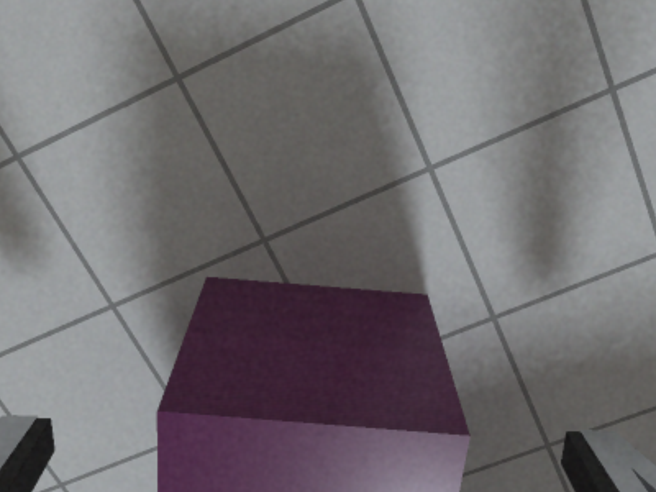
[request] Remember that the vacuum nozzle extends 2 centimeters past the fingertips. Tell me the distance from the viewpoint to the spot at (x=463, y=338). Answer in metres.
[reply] 0.114 metres
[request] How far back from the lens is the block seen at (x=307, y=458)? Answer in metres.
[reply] 0.08 metres
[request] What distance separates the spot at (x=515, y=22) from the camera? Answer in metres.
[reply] 0.095 metres
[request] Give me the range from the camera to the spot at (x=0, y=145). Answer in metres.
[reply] 0.101 metres
